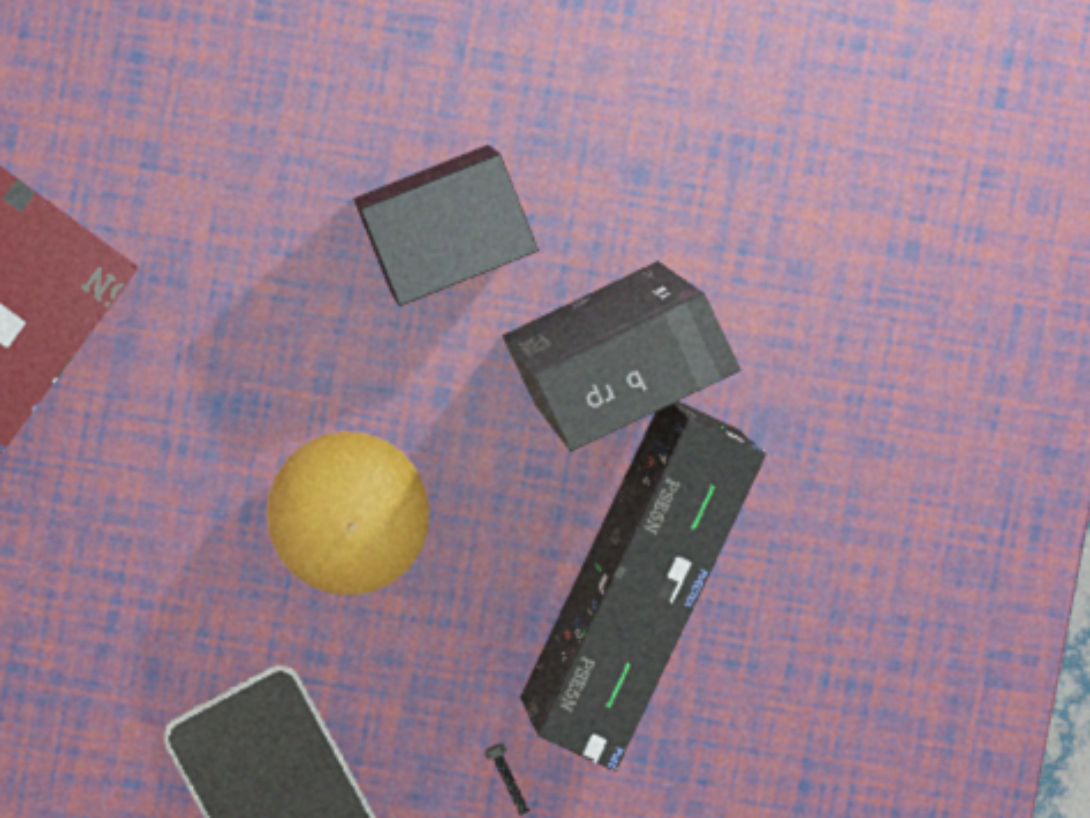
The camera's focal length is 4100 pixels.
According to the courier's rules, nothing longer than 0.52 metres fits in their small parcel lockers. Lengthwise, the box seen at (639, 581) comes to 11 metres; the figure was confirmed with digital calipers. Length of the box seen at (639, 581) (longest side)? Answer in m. That 11 metres doesn't fit this picture. I'd estimate 0.17 metres.
